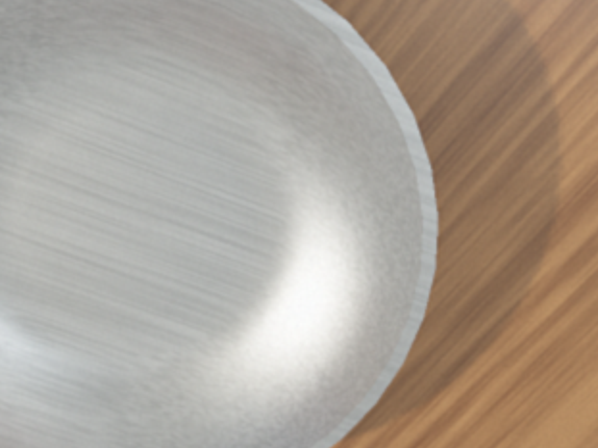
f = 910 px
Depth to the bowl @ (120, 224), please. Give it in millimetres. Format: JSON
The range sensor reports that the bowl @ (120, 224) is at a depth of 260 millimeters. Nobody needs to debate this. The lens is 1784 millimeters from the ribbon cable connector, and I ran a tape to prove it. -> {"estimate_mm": 260}
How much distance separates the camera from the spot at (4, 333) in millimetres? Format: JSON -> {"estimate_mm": 264}
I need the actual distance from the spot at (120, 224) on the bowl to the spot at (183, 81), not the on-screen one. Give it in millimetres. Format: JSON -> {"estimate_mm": 46}
